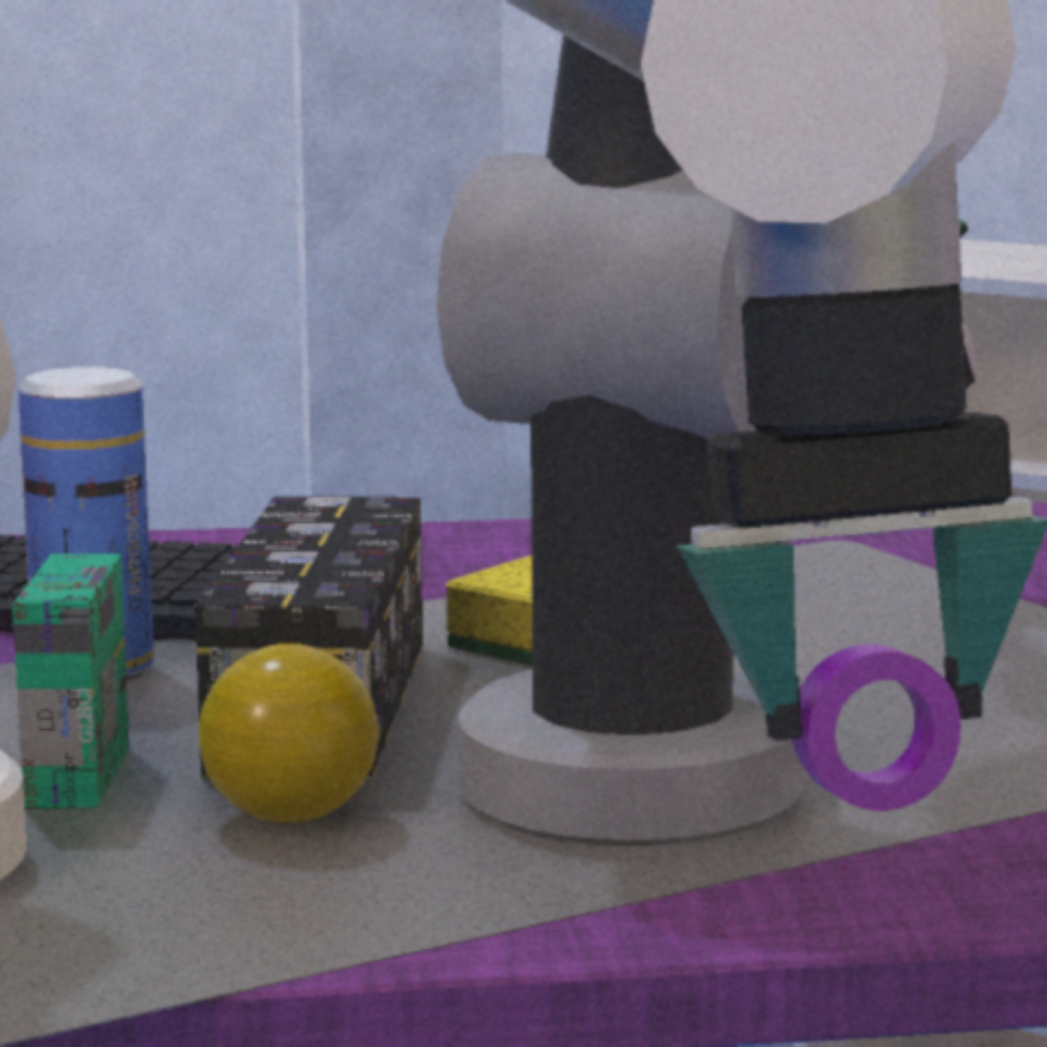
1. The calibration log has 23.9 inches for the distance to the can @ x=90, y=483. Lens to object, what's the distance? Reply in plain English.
That's 23.9 inches.
